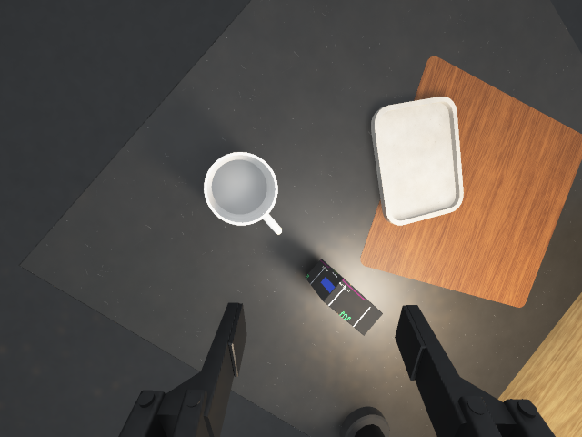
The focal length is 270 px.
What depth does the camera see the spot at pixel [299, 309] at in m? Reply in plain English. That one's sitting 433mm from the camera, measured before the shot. 0.433 m from the camera.
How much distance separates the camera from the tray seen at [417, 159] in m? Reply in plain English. The depth is 0.437 m.
